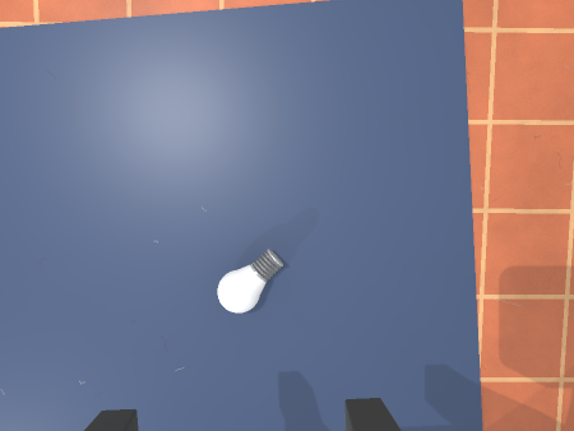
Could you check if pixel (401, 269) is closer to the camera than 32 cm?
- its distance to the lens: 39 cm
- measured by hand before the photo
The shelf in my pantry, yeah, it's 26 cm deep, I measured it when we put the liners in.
Nope.

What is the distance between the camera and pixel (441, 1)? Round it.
About 37 cm.

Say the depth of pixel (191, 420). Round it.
About 40 cm.

